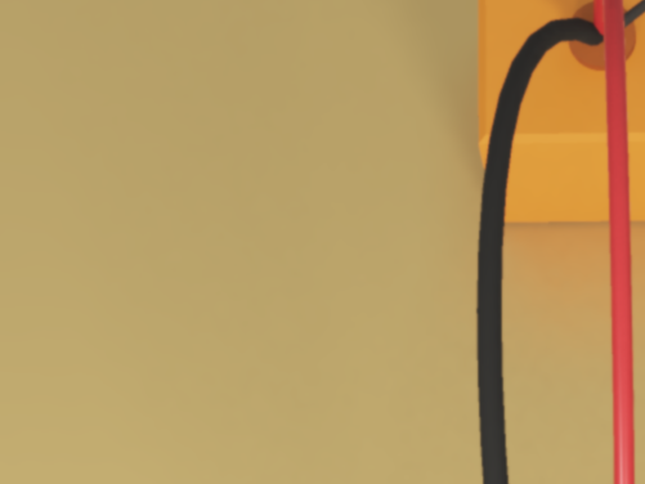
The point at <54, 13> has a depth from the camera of 133.2 cm.
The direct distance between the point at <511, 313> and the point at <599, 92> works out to 10.6 cm.
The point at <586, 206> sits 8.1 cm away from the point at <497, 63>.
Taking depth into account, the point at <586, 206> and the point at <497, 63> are 8.1 cm apart.
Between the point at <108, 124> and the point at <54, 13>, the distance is 3.7 cm.
